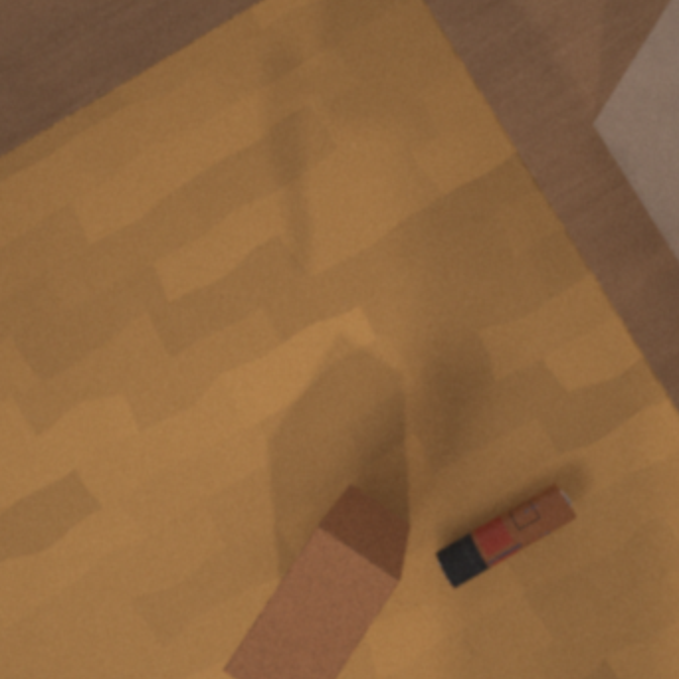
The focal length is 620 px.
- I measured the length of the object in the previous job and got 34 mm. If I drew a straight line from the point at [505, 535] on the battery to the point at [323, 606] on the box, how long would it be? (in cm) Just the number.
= 9.5
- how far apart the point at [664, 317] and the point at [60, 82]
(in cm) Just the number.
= 106.5
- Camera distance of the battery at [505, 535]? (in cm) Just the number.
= 27
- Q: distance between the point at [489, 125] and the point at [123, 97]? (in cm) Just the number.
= 18.3
